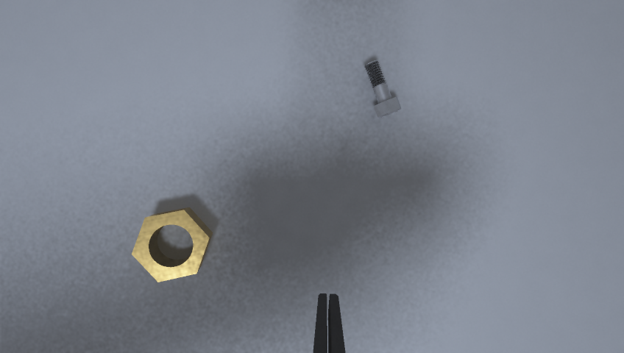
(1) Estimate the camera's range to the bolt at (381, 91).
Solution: Roughly 25 cm
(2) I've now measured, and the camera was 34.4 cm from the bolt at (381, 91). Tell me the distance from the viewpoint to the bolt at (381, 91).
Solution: 34.4 cm
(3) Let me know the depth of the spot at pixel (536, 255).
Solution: Roughly 38.7 cm
